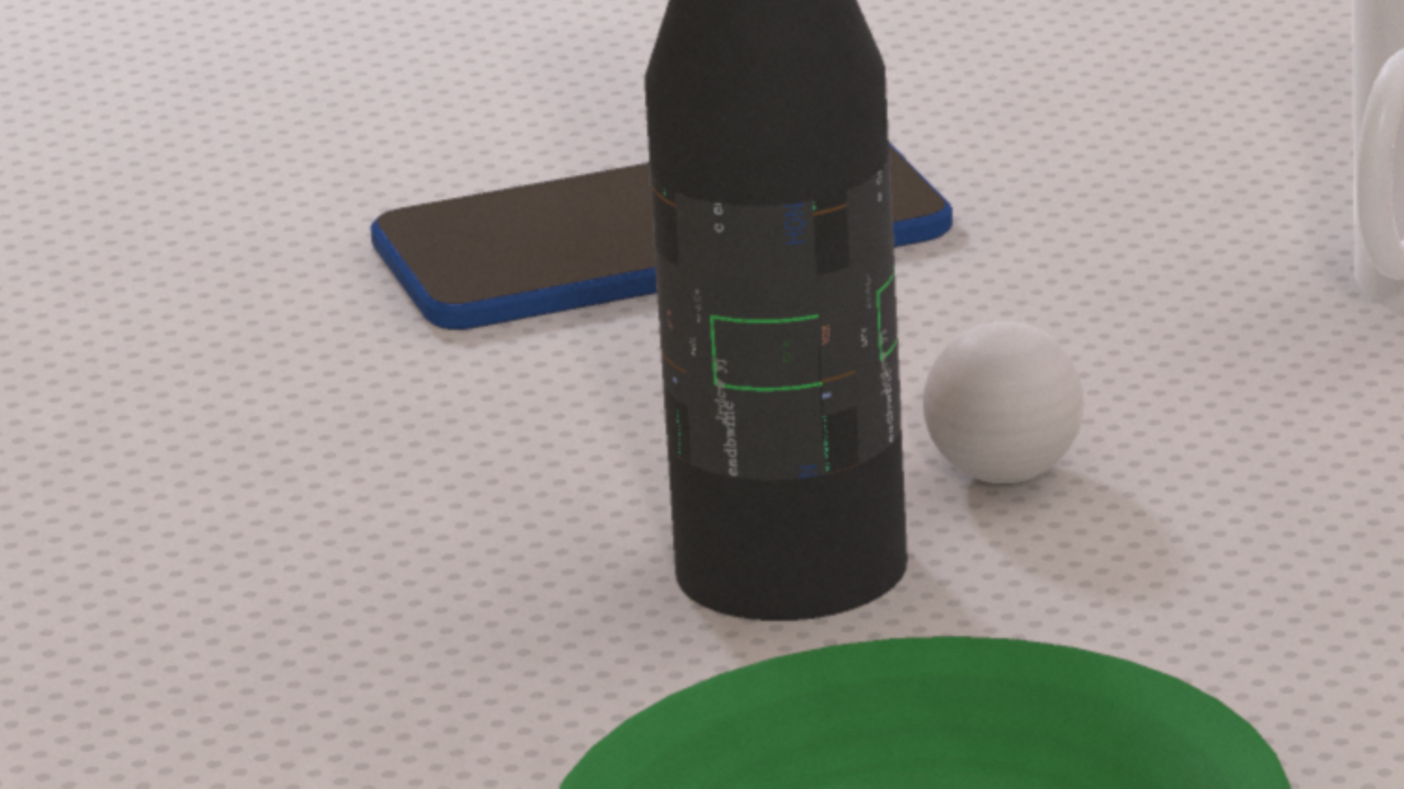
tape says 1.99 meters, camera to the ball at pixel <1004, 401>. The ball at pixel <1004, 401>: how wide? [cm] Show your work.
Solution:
Distance from the camera ~ 199.0 cm (from the question)
Edges: (923, 401), (1082, 401)
Apparent size = 1082 - 923 = 159 px
Focal length ~ 5520 px
Real size = distance from the camera * apparent size / focal length = 199.0 * 159 / 5520 = 5.7 cm
